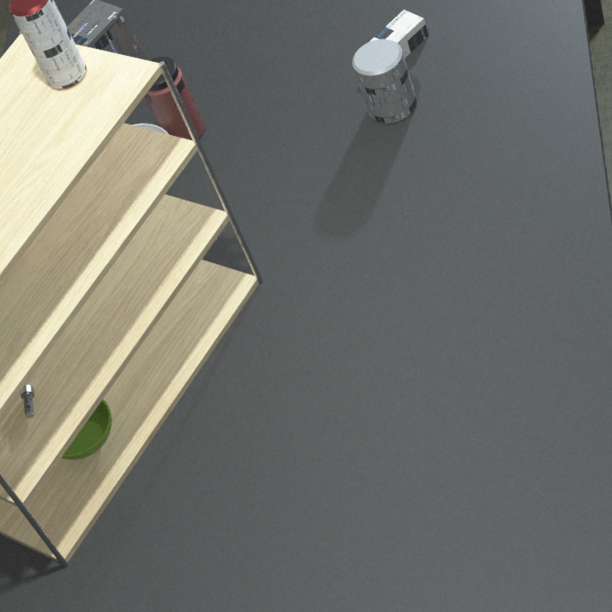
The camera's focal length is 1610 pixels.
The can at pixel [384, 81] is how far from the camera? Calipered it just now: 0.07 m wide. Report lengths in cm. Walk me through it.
Real size: about 7.0 cm (from the question)
Opposite edges: (360, 88), (408, 74)
Size in pixels = sqrt((408 - 360)^2 + (88 - 74)^2) = 50 px
Distance = focal length * real size / size in pixels = 1610 * 7.0 / 50 = 225.4 cm
